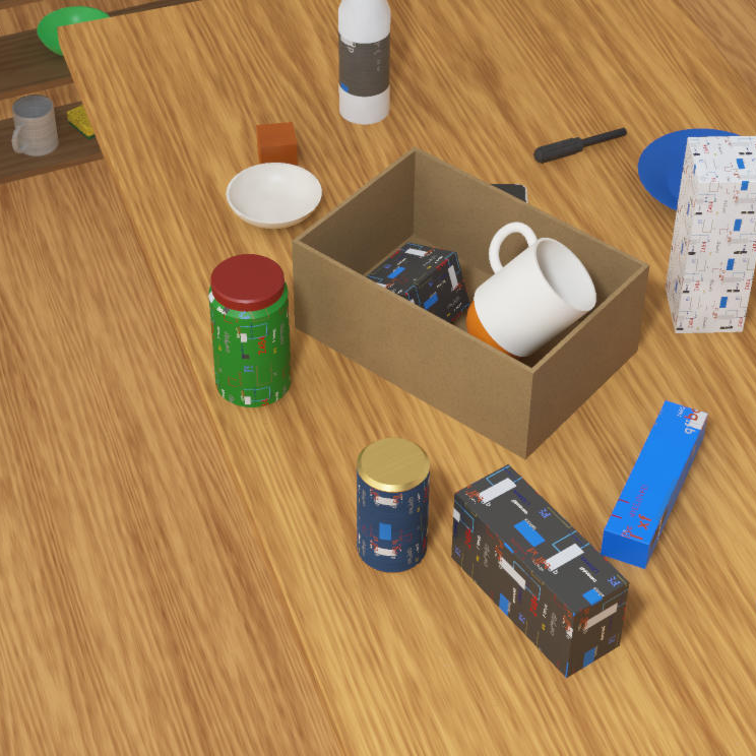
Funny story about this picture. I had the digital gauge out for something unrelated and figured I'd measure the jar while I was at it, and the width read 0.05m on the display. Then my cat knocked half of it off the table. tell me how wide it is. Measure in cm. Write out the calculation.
Real span = 5.0 cm (as stated)
No estimate is needed, so the answer is 5.0 cm.
